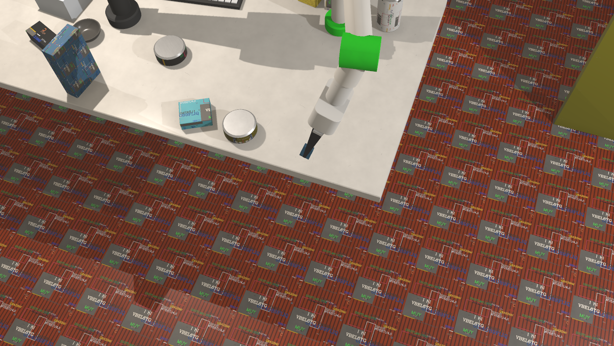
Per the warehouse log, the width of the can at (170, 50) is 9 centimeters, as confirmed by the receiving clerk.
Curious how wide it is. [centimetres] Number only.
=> 9
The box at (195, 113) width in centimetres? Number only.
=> 9
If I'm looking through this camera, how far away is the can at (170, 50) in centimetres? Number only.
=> 178
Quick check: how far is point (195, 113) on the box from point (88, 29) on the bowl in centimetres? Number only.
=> 49
